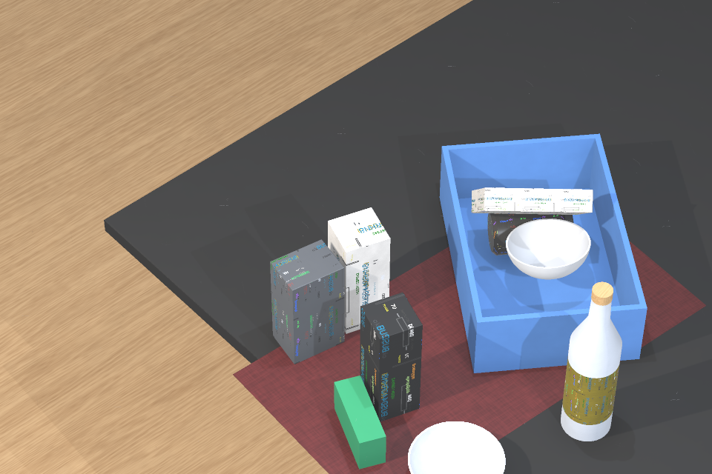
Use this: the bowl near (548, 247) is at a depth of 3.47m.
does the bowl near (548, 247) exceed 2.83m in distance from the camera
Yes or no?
Yes.
